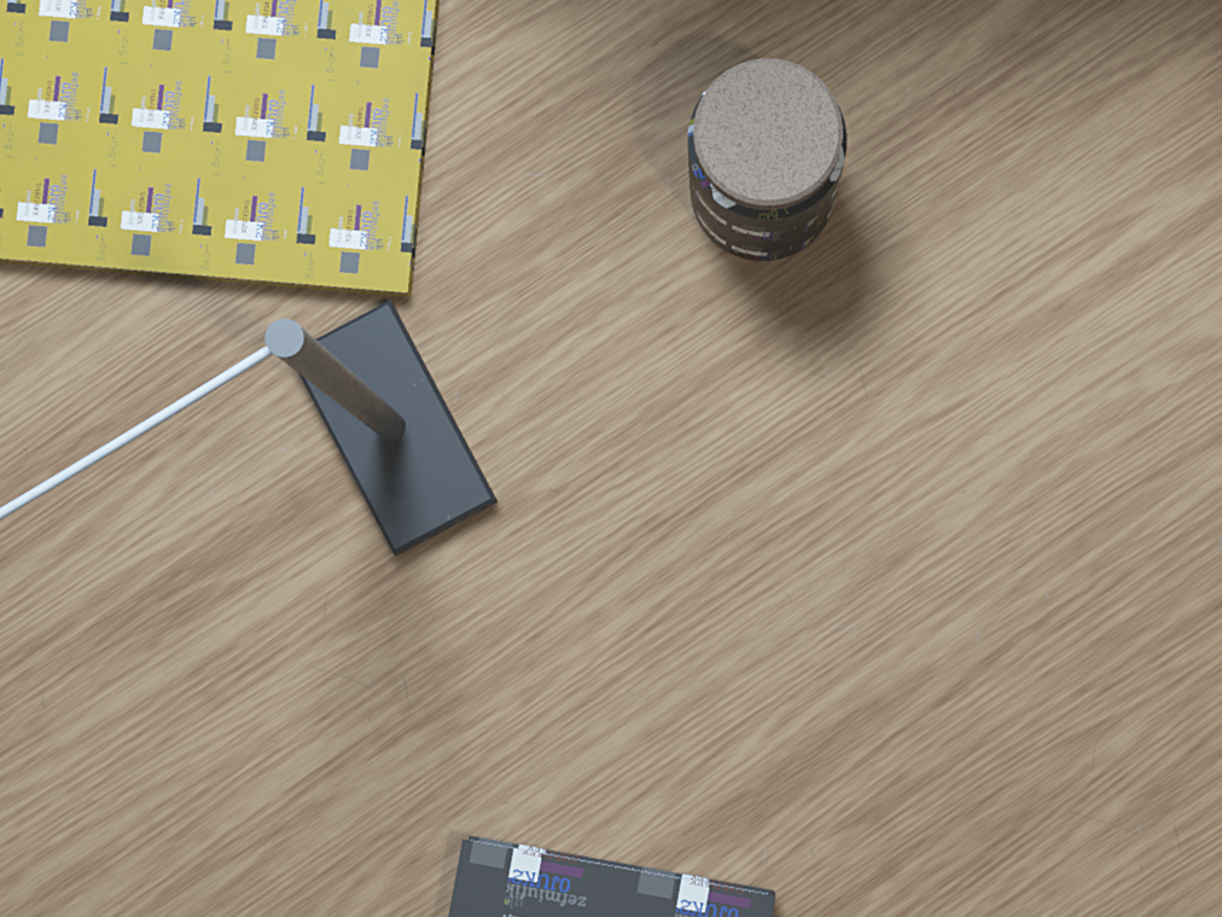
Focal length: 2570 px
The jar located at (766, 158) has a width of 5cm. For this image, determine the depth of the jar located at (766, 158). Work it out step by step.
Physical size ≈ 5.0 cm (from the question)
Edges: (688, 159), (844, 159)
Size in pixels = 844 - 688 = 156 px
Depth = focal length * physical size / size in pixels = 2570 * 5.0 / 156 = 82.4 cm
